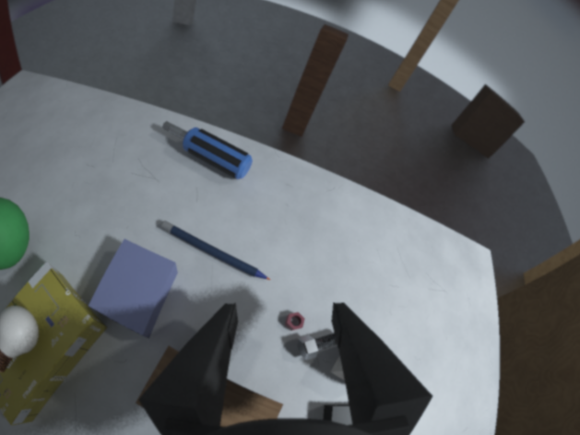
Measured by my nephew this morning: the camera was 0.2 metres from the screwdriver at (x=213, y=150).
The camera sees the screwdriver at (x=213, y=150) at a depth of 0.2 metres.
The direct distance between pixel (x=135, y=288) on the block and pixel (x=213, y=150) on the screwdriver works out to 0.12 metres.
